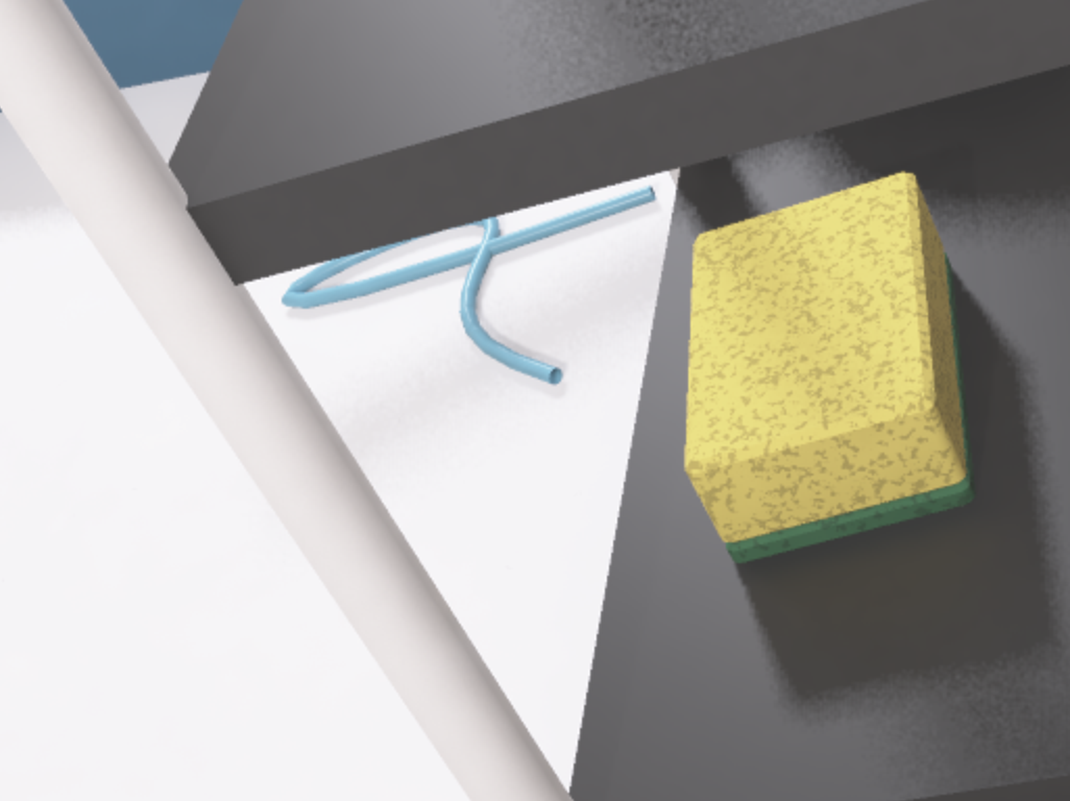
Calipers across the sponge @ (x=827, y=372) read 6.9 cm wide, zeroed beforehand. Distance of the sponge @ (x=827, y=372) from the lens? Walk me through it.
Real size = 6.9 cm (as stated)
Opposite edges: (689, 402), (958, 332)
Size in pixels = √((958 − 689)² + (402 − 332)²) = 278 px
Focal length ≈ 2310 px
Distance from the camera = focal length × real size ÷ size in pixels = 2310 × 6.9 ÷ 278 = 57.3 cm
